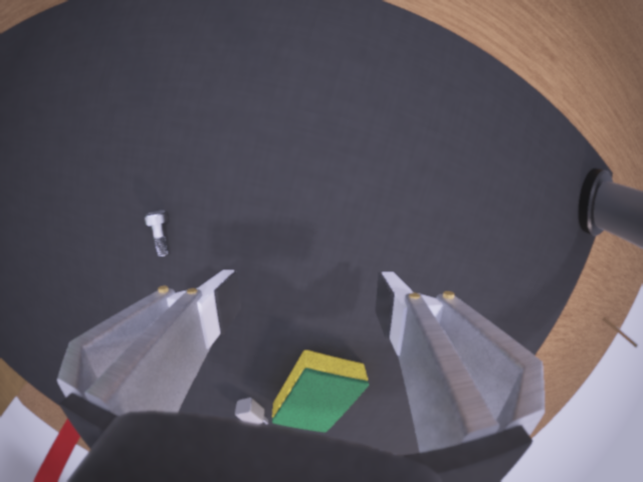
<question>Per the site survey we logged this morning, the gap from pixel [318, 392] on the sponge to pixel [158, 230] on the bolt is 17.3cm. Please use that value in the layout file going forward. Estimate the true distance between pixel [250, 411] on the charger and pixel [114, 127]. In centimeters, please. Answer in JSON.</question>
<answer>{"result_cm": 26.9}</answer>
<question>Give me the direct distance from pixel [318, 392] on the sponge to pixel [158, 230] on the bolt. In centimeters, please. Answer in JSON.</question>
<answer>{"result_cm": 17.3}</answer>
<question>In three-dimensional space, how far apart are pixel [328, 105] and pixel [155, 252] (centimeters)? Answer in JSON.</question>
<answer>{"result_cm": 15.8}</answer>
